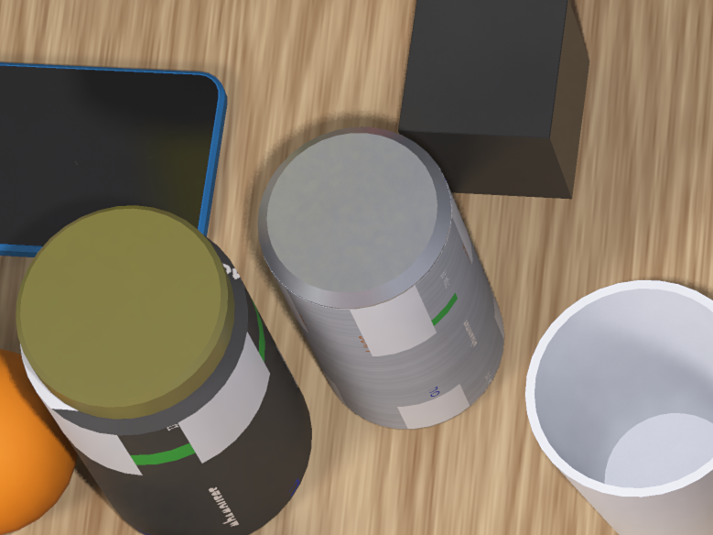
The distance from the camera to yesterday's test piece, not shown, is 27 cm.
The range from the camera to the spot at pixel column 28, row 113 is 186 cm.
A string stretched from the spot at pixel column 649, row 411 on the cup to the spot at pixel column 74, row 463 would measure 20 cm.
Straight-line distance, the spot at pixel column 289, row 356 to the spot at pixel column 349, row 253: 13 cm.
